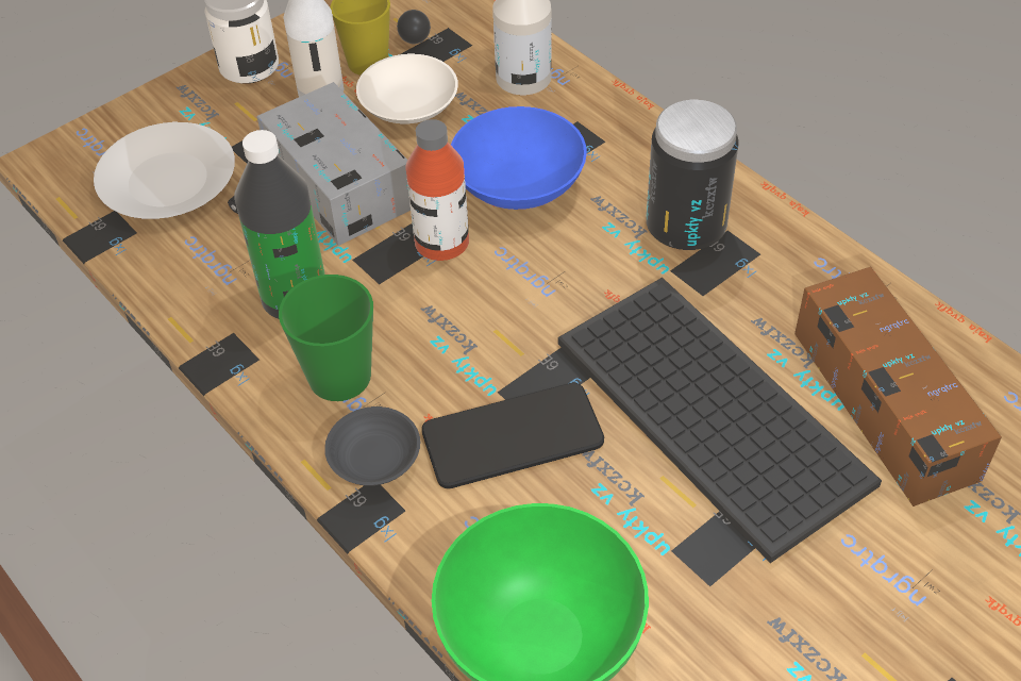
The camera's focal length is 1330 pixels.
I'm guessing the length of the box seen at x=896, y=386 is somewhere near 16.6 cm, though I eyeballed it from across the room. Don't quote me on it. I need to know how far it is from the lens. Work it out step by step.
Real size ≈ 22.3 cm
Opposite edges: (826, 281), (966, 485)
Size in the image = sqrt((966 - 826)^2 + (485 - 281)^2) = 247 px
Depth = focal length * real size / size in the image = 1330 * 22.3 / 247 = 120.1 cm
